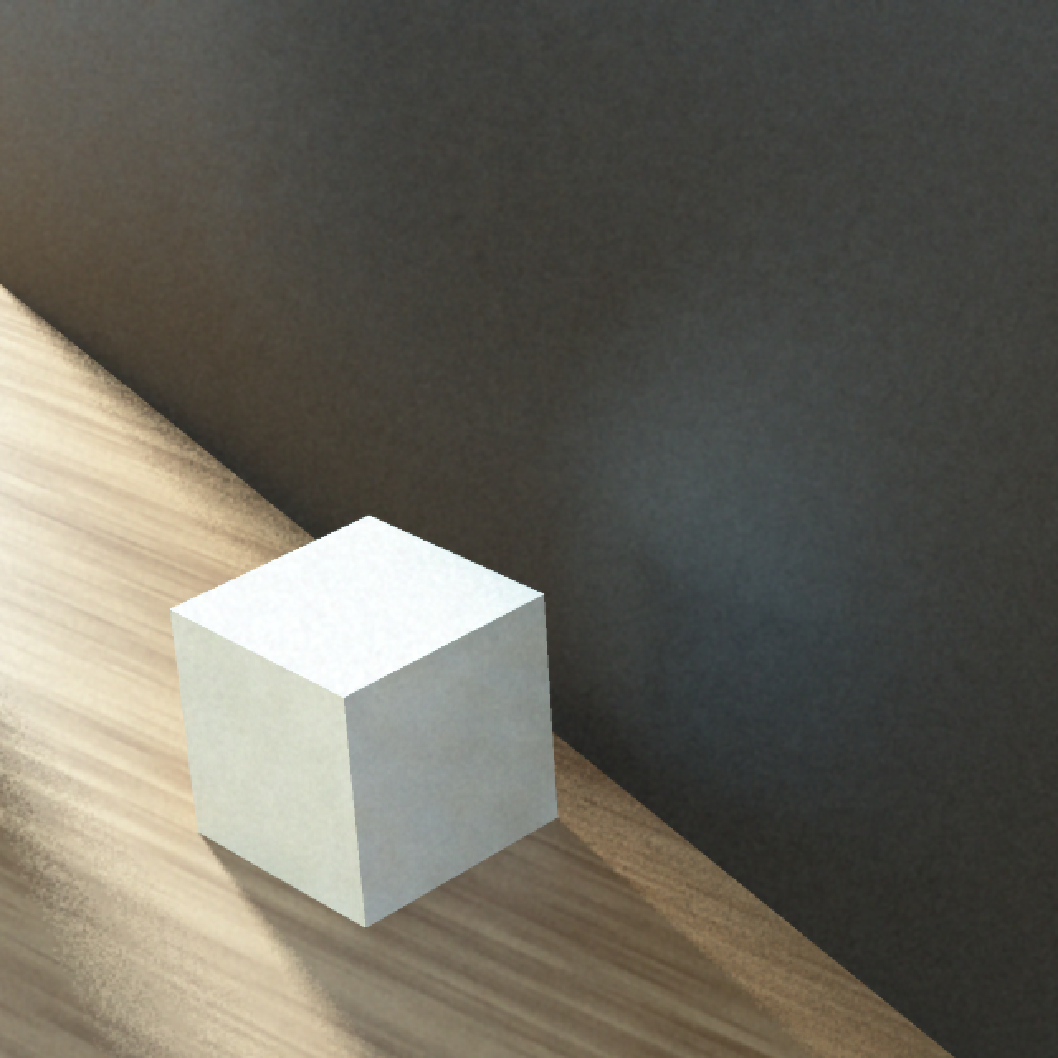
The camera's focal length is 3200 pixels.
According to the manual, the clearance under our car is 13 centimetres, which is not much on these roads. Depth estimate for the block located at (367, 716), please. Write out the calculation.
Real span ~ 6.9 cm
Opposite edges: (188, 743), (549, 699)
Span in the image = sqrt((549 - 188)**2 + (743 - 699)**2) = 364 px
Depth = focal length * real span / span in the image = 3200 * 6.9 / 364 = 60.7 cm
